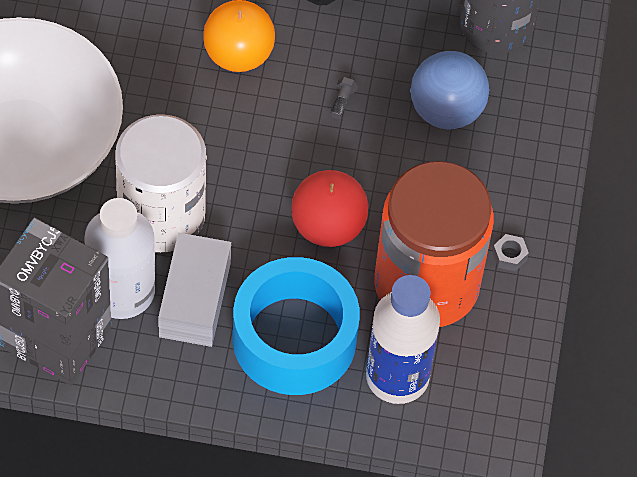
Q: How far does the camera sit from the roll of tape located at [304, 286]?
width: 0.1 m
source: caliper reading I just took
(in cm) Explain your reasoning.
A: True span ≈ 10.0 cm, as given
Endpoints: (233, 326), (358, 326)
Apparent span = 358 − 233 = 125 px
Focal length ≈ 2830 px
Depth = focal length × true span ÷ apparent span = 2830 × 10.0 ÷ 125 = 226.4 cm
